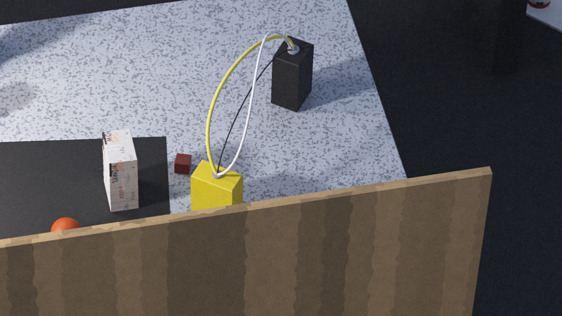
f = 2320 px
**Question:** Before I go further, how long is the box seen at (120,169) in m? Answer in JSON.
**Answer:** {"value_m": 0.18}

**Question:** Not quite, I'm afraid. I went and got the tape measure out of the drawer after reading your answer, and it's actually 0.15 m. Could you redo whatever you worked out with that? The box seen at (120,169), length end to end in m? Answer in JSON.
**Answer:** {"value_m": 0.15}

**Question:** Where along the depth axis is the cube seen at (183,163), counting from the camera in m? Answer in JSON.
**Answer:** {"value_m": 4.19}

